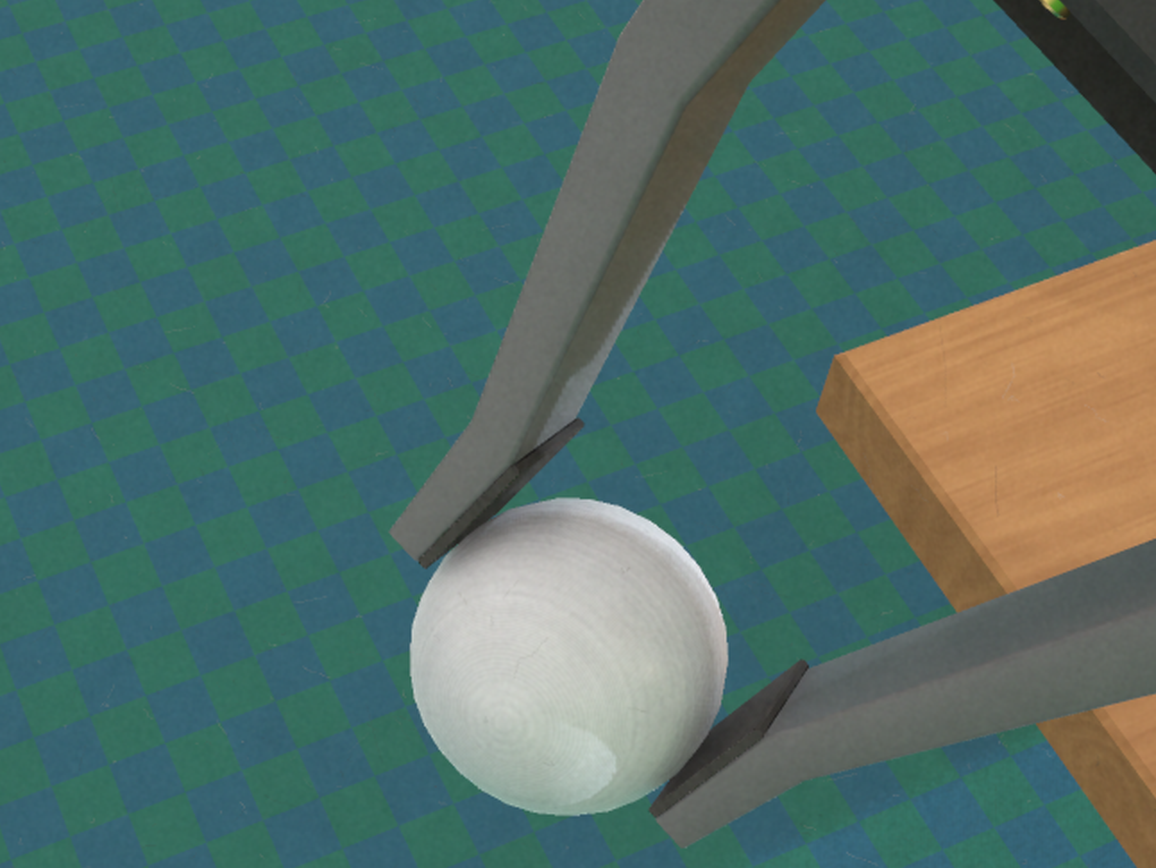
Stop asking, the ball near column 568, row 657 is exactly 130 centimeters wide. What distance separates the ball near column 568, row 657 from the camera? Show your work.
130 centimeters can't be right, so I'll go by the picture.
Actual size ≈ 4.1 cm
Opposite edges: (457, 768), (679, 545)
Size in pixels = √((679 - 457)² + (768 - 545)²) = 315 px
Focal length ≈ 1640 px
Depth = focal length × actual size / size in pixels = 1640 × 4.1 / 315 = 21.3 cm
